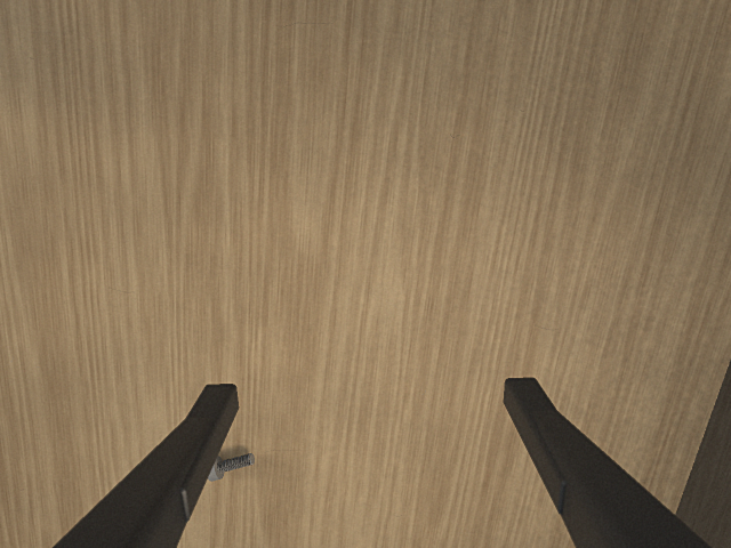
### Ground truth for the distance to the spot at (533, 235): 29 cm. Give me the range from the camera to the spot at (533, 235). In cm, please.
No need to estimate: it's 29 cm.

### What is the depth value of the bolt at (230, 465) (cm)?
It's 32.3 cm away.

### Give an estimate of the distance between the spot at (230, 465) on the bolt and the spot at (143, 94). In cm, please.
It comes to 23.6 cm.

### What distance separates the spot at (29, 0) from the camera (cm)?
The depth is 25 cm.

